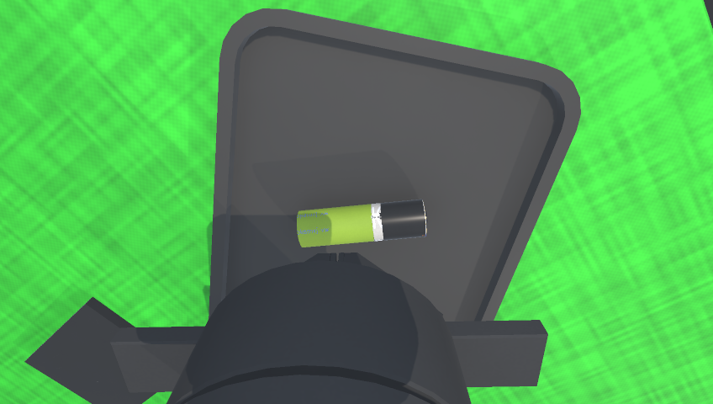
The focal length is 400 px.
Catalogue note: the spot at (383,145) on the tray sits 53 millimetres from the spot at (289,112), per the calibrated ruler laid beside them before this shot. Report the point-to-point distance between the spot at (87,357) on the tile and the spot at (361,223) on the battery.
229 millimetres
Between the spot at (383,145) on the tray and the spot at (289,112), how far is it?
53 millimetres
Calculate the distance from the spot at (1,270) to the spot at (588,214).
374 millimetres
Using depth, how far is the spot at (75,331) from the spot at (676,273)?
396 millimetres
